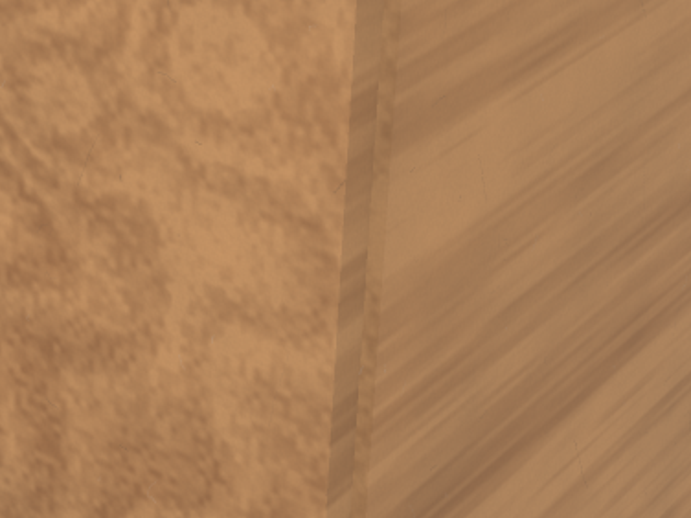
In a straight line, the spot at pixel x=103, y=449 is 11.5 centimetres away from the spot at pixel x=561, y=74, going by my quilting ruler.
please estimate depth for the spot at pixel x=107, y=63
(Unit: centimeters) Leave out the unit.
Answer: 41.5
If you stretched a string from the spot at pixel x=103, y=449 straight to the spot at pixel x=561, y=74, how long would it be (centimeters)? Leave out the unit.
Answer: 11.5
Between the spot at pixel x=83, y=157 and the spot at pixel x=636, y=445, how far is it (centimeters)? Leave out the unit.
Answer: 17.6
